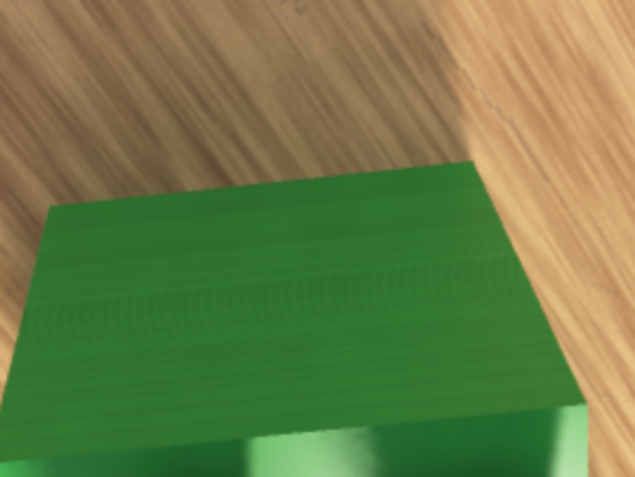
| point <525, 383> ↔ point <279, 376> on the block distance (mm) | 20 |
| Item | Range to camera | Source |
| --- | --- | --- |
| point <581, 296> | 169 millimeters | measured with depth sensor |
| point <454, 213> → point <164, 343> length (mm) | 38 |
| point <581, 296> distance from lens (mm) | 169 |
